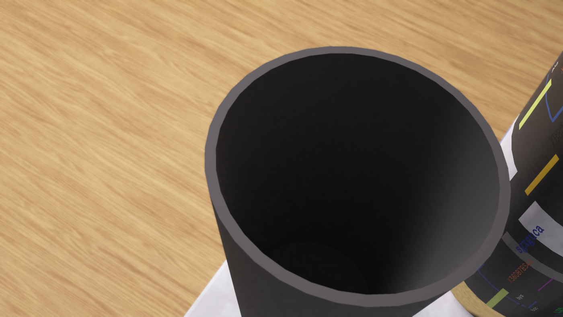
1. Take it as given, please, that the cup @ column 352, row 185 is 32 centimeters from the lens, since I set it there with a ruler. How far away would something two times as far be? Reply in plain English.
That would be 64 centimeters.
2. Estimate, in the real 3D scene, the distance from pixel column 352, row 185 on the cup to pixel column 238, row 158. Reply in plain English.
8.3 centimeters
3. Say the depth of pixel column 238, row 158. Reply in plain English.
It's 26.1 centimeters away.
